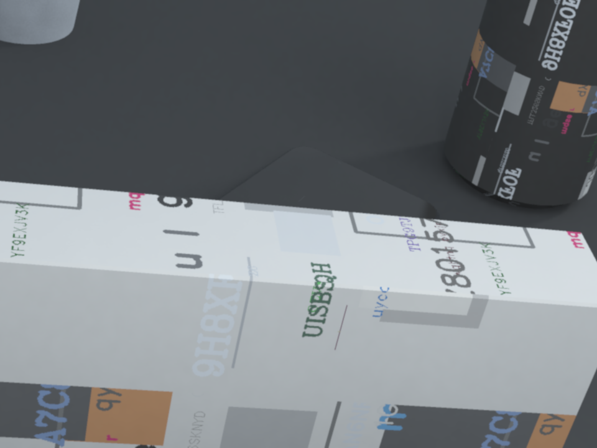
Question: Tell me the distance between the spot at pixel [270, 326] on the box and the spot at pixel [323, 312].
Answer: 1.5cm

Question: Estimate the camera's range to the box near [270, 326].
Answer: 33.9cm

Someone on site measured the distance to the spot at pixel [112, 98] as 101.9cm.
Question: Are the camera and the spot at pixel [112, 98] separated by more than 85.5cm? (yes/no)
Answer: yes

